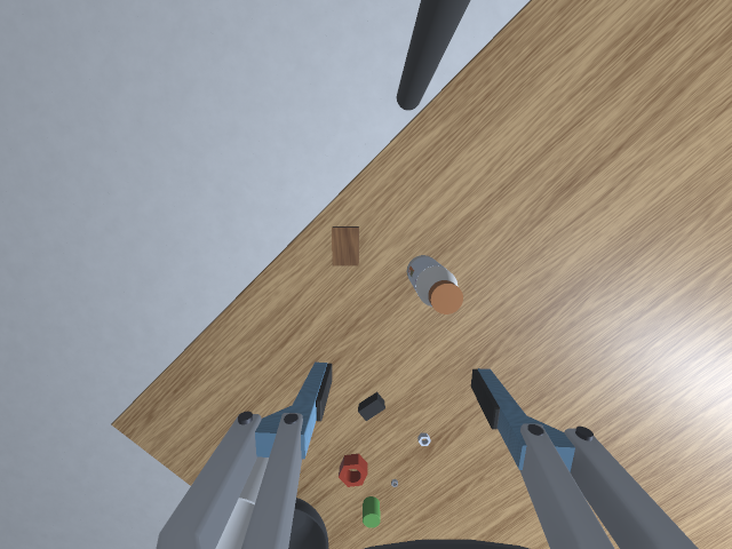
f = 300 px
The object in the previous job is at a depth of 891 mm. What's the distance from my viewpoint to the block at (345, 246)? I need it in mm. 382 mm
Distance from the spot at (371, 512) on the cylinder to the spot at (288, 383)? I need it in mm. 235 mm
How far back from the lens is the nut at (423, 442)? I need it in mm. 460 mm
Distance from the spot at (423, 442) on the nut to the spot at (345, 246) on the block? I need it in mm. 320 mm
